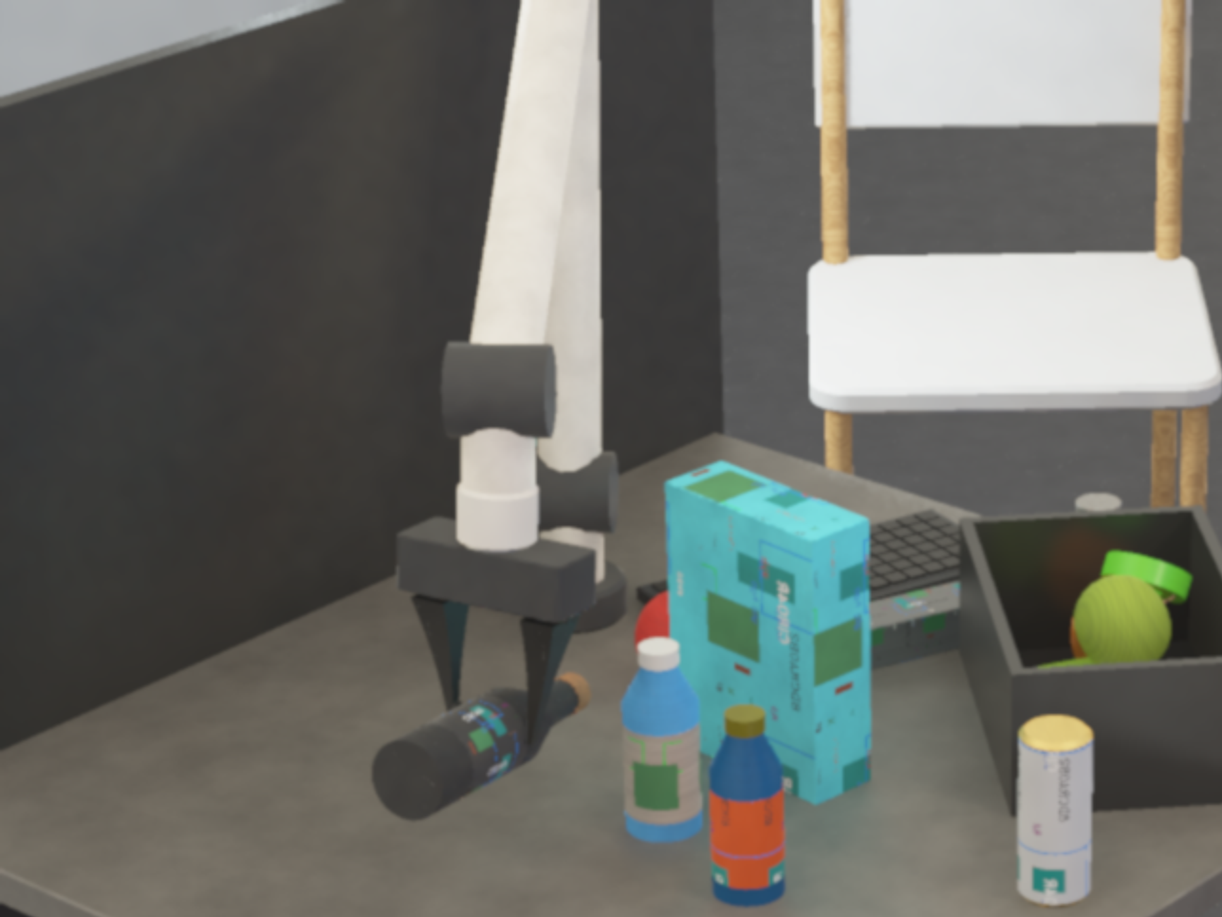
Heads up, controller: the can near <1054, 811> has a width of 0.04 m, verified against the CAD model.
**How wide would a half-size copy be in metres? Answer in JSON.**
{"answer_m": 0.02}

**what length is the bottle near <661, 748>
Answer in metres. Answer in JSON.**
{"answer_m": 0.12}

